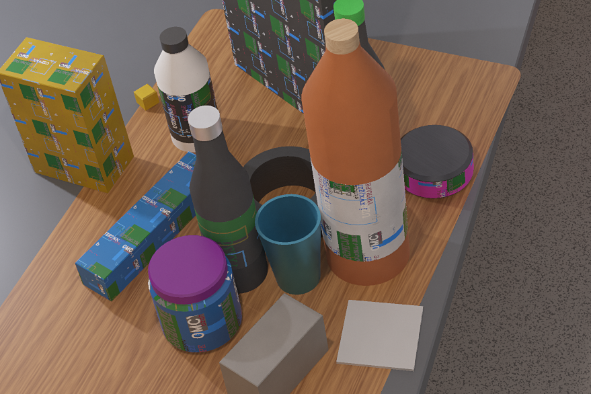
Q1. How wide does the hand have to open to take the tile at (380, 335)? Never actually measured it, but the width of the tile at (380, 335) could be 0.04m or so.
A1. approx. 0.08m

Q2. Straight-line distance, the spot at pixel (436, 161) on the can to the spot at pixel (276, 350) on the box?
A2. approx. 0.3m

